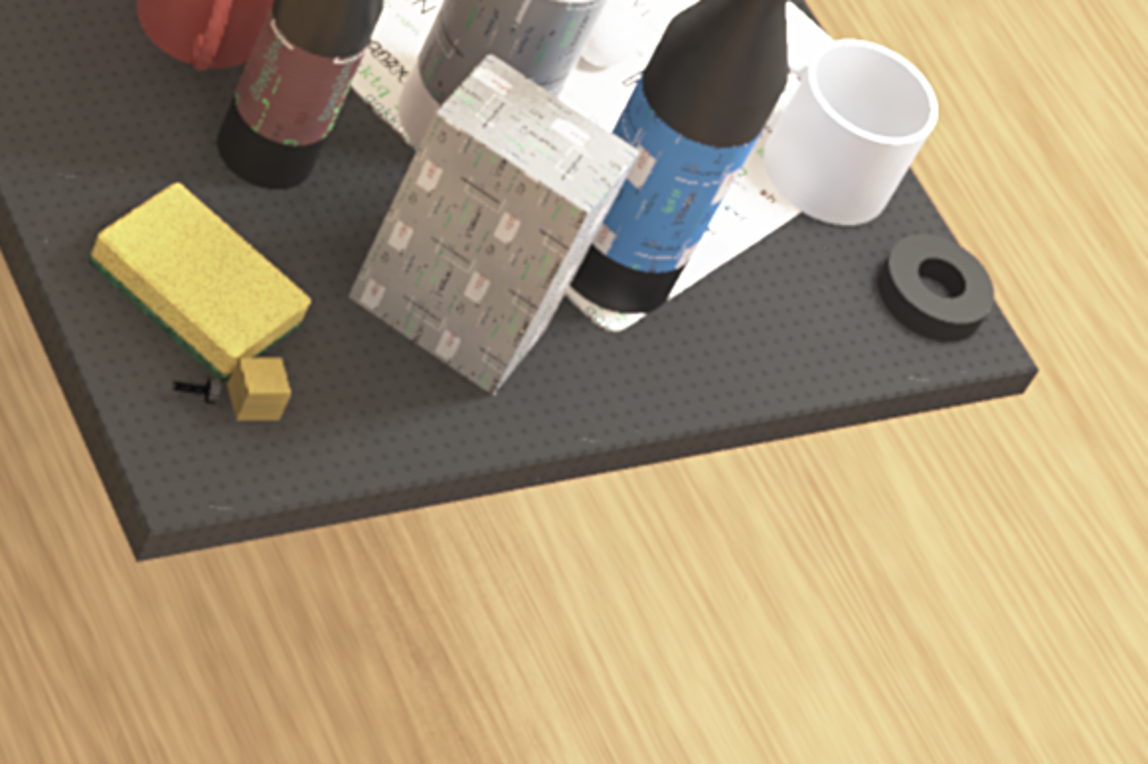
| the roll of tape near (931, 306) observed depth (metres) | 2.25 |
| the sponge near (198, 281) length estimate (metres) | 0.11 |
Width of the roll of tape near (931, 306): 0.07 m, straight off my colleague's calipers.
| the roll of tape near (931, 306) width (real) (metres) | 0.07 |
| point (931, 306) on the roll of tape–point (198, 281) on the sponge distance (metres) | 0.49 |
